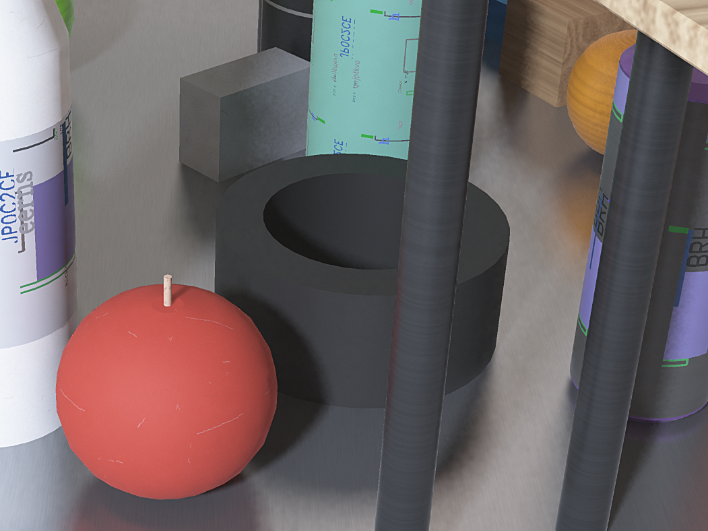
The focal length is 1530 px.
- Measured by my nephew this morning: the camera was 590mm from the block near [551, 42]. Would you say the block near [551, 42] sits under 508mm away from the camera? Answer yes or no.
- No
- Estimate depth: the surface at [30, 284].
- 371mm
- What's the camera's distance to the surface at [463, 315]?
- 413mm
